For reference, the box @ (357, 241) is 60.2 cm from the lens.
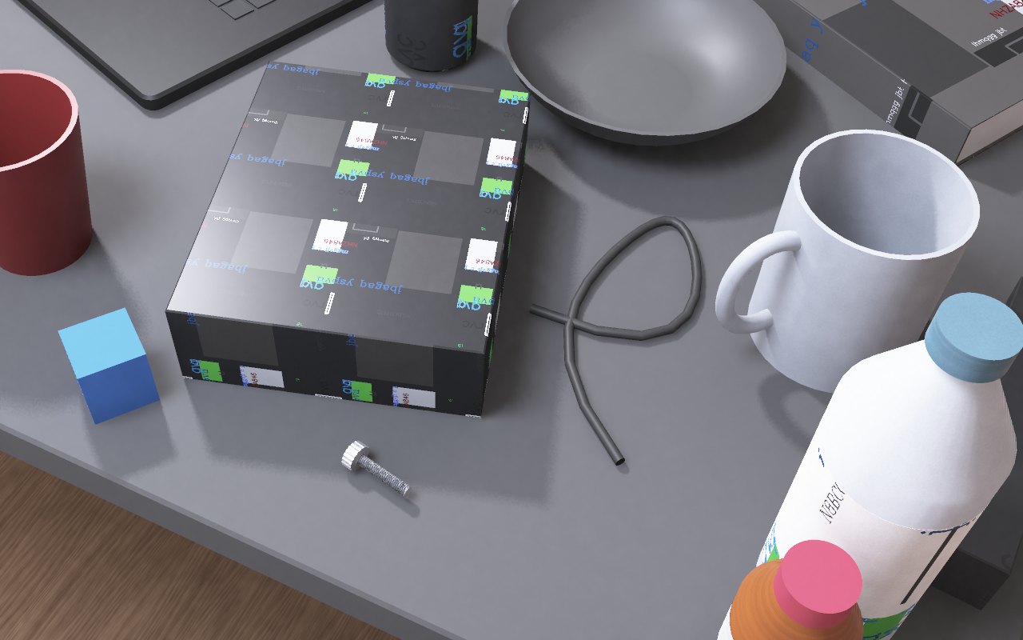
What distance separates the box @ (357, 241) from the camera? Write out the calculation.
Depth ~ 60.2 cm (your figure)
So the depth is 60.2 cm.
